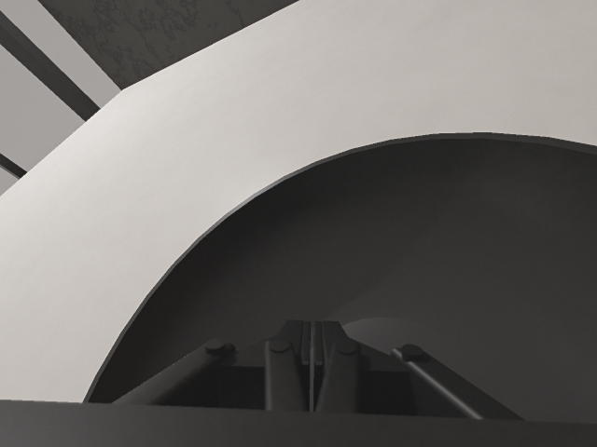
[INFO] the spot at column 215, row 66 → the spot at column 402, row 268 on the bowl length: 24 inches
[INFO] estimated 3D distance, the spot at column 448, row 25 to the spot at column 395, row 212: 9 inches
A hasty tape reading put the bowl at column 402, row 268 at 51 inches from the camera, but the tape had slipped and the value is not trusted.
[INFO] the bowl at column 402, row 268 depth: 5 inches
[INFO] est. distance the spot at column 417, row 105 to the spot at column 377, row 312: 6 inches
